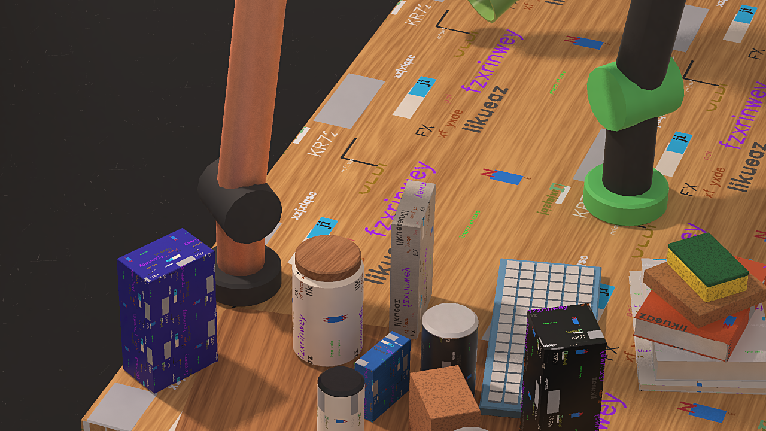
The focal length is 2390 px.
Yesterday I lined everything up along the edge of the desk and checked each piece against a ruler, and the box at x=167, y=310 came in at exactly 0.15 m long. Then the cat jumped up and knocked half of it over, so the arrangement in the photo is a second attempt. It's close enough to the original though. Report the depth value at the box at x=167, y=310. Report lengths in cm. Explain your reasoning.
True size ≈ 15.0 cm (as stated)
Opposite edges: (164, 236), (173, 384)
Size in the image = √((173 − 164)² + (384 − 236)²) = 148 px
Distance from the camera = focal length × true size ÷ size in the image = 2390 × 15.0 ÷ 148 = 242.2 cm
